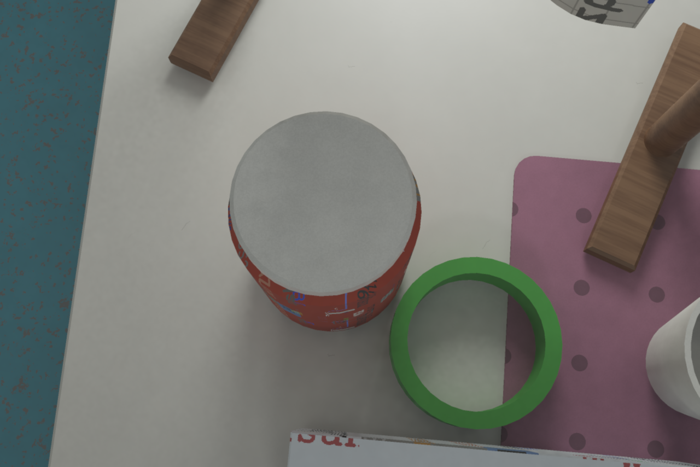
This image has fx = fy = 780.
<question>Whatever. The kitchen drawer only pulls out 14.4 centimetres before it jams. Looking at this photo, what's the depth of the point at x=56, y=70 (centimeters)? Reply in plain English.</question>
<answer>Around 117.6 centimetres.</answer>
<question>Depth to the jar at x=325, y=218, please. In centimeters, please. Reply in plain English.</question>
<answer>Close to 33.4 centimetres.</answer>
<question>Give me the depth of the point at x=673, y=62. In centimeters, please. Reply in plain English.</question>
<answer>Estimated at 48.1 centimetres.</answer>
